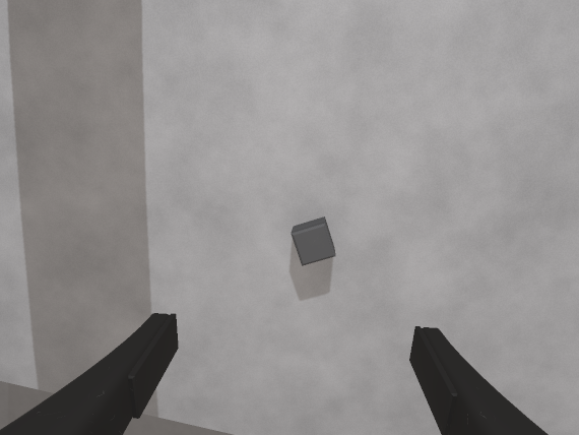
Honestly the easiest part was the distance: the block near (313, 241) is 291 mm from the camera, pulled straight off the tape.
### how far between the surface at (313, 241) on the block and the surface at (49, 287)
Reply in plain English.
From the surface at (313, 241) on the block to the surface at (49, 287) it is 283 mm.

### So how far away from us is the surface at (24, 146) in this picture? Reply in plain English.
The depth of the surface at (24, 146) is 328 mm.

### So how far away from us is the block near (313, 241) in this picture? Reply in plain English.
The camera is separated from the block near (313, 241) by 291 mm.

